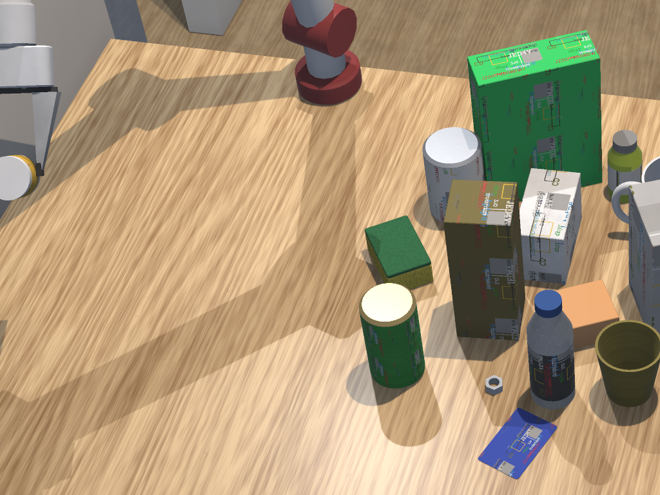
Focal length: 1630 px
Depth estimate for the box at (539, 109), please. 2 m.
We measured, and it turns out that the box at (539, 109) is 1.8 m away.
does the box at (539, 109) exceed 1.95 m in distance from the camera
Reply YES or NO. NO.
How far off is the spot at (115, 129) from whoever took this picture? 2.08 m.
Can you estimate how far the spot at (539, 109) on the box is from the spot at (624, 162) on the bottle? 0.12 m.
